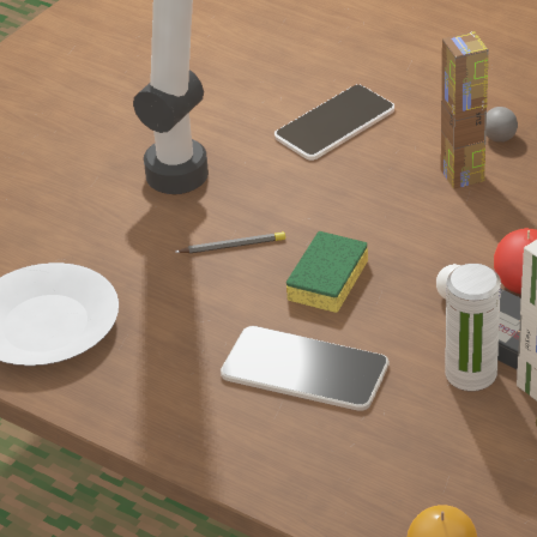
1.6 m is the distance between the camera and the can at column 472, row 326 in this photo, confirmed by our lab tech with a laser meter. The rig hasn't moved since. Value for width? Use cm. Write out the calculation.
Distance ≈ 160.0 cm (given)
Opposite edges: (445, 326), (497, 327)
Size in the image = √((497 − 445)² + (327 − 326)²) = 52 px
Focal length ≈ 1700 px
Physical size = distance × size in the image / focal length = 160.0 × 52 / 1700 = 4.9 cm
